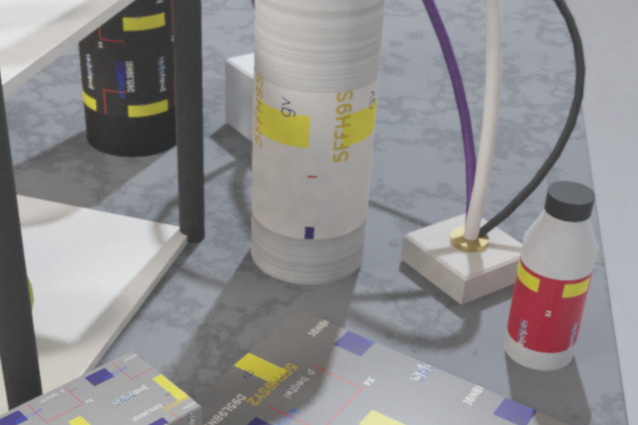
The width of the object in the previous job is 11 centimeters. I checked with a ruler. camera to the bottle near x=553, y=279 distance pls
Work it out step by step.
Real span ≈ 4.7 cm
Endpoints: (518, 267), (590, 283)
Apparent span = √((590 - 518)² + (283 - 267)²) = 74 px
Focal length ≈ 1030 px
Distance from the camera = focal length · real span / apparent span = 1030 · 4.7 / 74 = 65.4 cm
